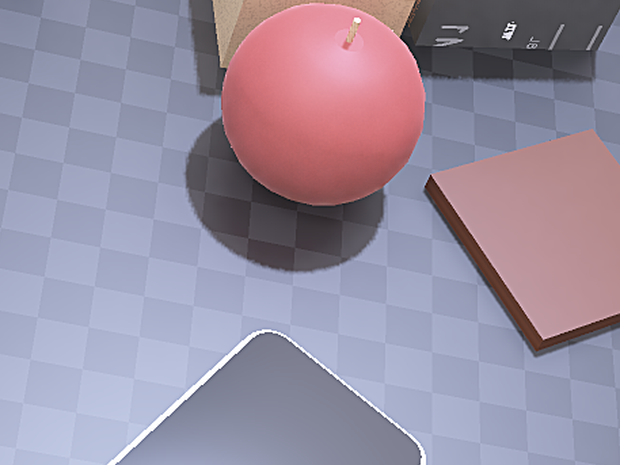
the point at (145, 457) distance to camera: 61.2 centimeters.
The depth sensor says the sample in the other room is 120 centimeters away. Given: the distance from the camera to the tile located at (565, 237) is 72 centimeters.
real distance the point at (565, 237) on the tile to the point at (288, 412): 14.3 centimeters.
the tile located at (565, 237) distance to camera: 72 centimeters.
